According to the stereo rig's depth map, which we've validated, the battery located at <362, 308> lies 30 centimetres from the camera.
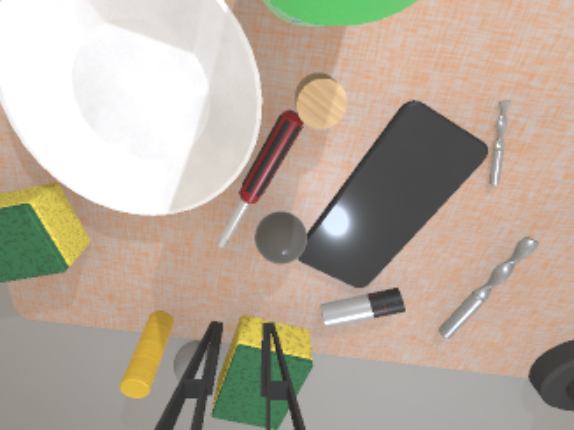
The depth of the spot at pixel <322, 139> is 23.8 centimetres.
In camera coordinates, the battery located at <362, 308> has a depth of 30 centimetres.
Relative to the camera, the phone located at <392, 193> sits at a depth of 25.4 centimetres.
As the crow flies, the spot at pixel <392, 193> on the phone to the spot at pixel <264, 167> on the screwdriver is 10 centimetres.
